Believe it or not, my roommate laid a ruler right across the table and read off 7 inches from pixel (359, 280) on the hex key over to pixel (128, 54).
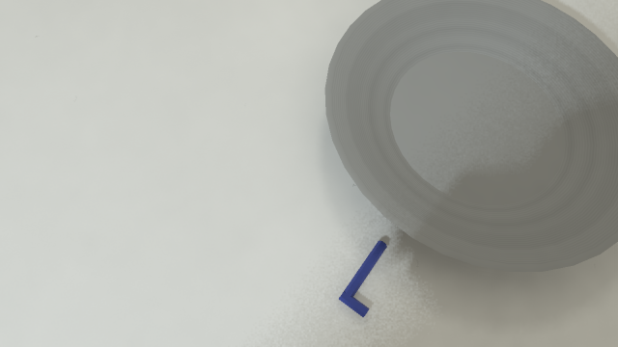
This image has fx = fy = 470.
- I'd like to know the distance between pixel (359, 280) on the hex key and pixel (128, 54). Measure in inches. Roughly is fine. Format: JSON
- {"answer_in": 7}
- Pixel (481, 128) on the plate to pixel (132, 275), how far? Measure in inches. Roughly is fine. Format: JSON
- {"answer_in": 8}
